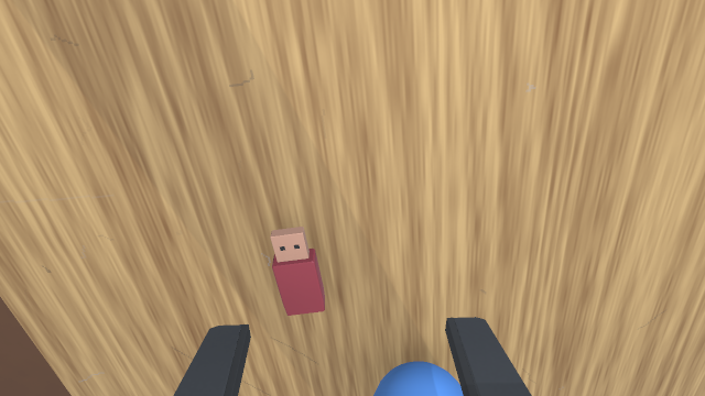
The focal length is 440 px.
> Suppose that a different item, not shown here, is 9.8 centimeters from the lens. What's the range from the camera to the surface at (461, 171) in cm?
15.4 centimeters
